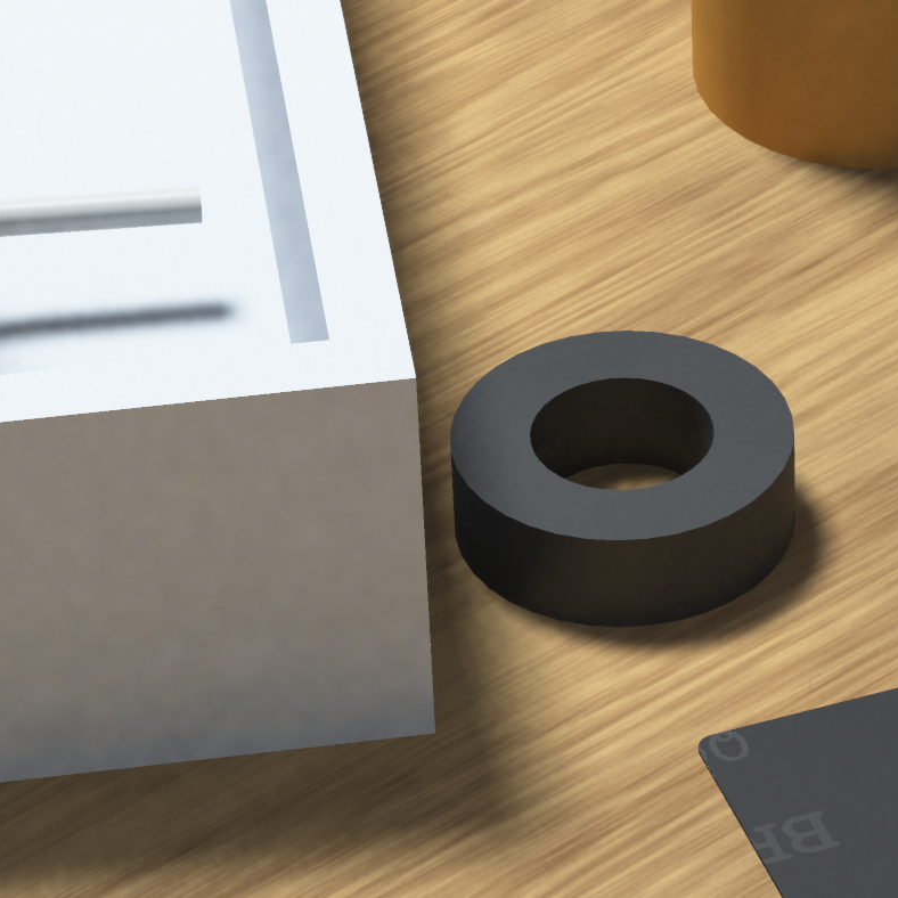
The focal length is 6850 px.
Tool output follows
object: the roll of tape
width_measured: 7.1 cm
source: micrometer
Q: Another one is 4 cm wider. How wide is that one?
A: 11.1 cm
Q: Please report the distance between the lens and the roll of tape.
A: 140.5 cm
